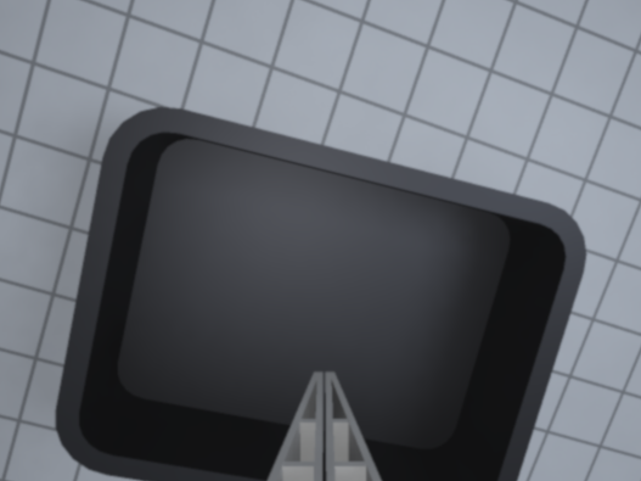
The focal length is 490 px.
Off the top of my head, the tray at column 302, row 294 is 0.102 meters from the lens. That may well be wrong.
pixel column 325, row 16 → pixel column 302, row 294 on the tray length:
0.116 meters.
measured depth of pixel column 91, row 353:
0.169 meters.
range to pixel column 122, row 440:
0.183 meters.
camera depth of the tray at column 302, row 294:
0.215 meters.
